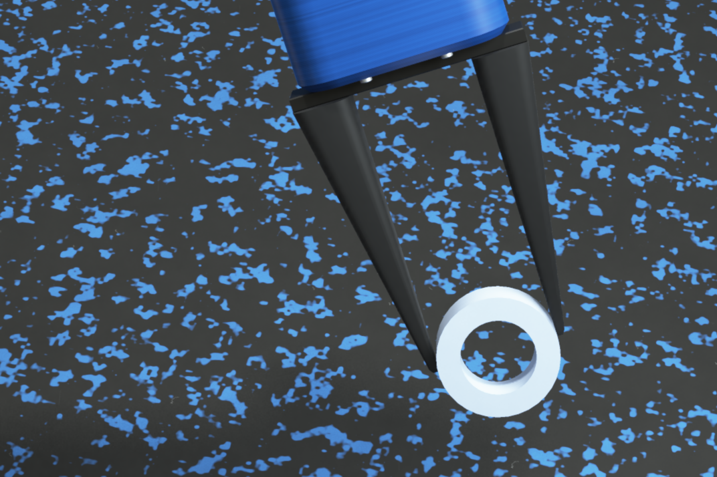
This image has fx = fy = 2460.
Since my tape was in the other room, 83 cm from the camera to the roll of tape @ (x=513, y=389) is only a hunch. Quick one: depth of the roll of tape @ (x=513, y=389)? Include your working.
Physical size ≈ 5.2 cm
Edge pixels: (436, 352), (560, 352)
Size in pixels = 560 − 436 = 124 px
Distance from the camera = focal length × physical size / size in pixels = 2460 × 5.2 / 124 = 103.2 cm
